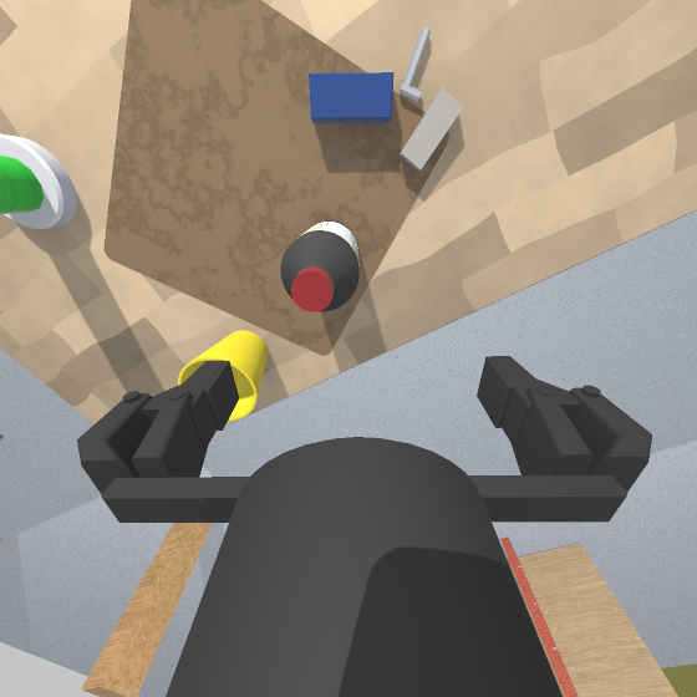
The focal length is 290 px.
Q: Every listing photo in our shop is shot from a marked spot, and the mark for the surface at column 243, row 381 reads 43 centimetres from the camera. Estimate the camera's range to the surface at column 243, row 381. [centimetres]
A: 43cm
